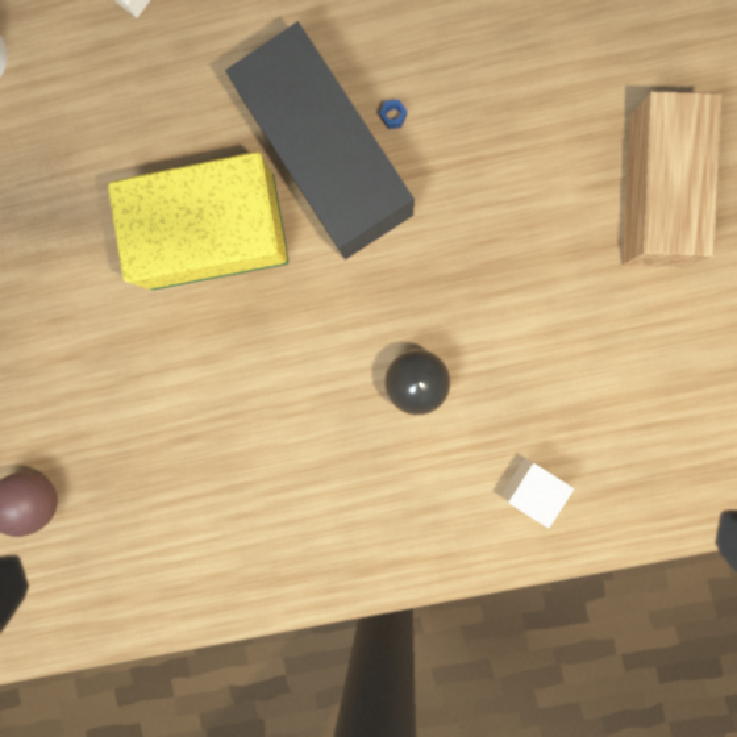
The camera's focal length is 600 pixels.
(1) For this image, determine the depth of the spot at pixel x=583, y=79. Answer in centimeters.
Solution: 40.7 cm
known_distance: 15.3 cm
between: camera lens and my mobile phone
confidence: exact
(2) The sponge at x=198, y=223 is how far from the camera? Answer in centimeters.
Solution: 38.1 cm
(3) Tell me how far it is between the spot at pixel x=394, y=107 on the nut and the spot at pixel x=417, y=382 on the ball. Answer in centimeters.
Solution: 19.2 cm
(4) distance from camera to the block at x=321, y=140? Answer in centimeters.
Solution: 37.9 cm
